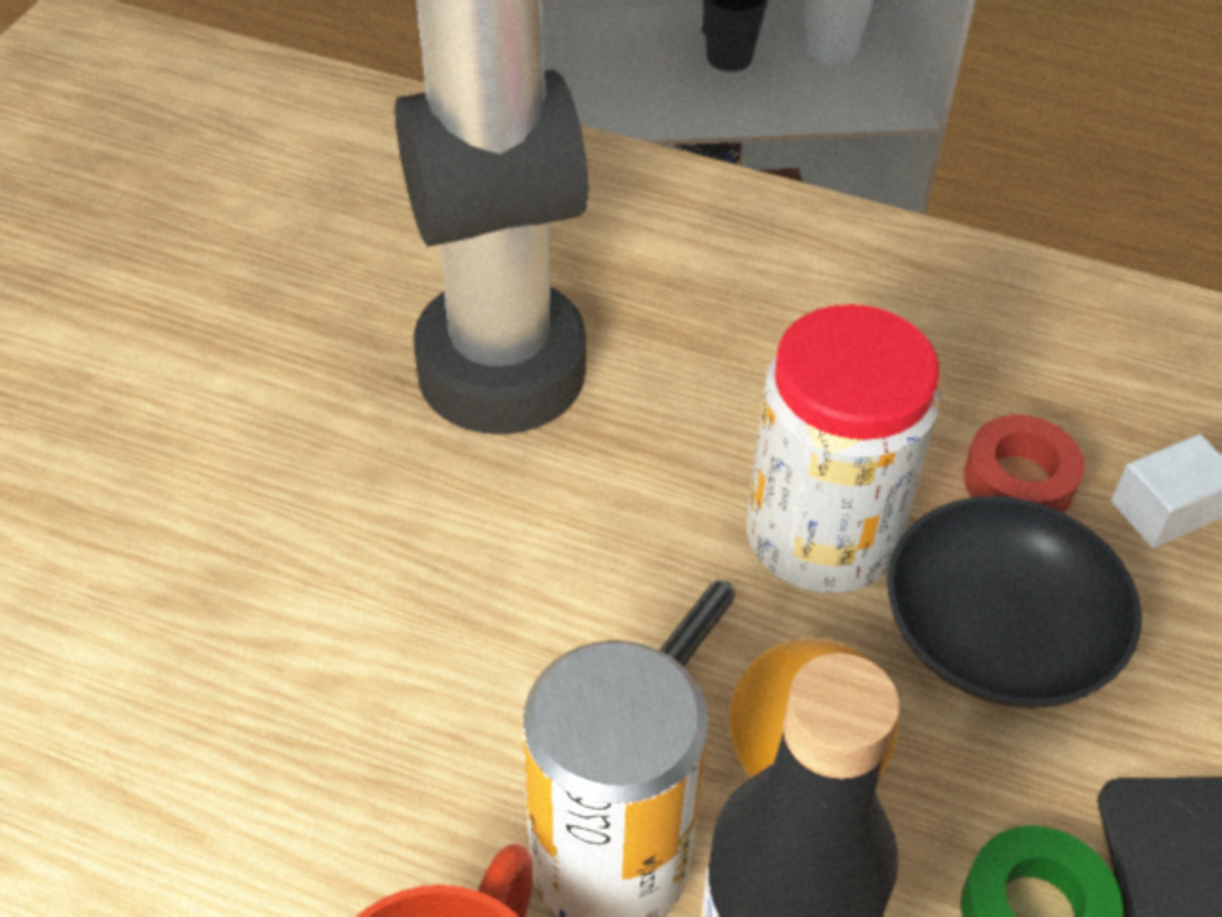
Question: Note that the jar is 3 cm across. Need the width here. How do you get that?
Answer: Physical size ≈ 3.0 cm, as given
There's nothing to calculate: the width is 3.0 cm.
